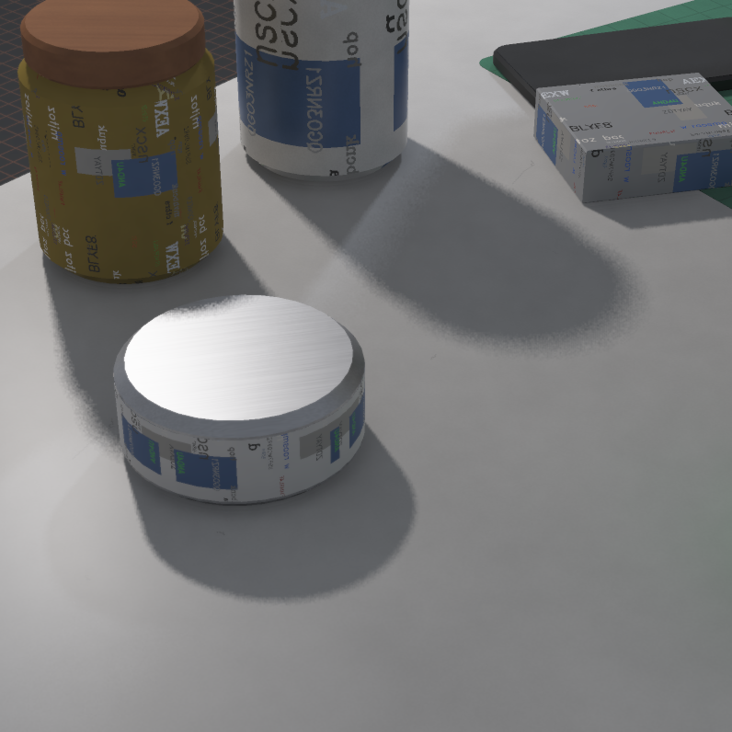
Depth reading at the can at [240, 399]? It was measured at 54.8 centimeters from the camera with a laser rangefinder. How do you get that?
Depth = 54.8 cm (from the question)
So the depth is 54.8 cm.
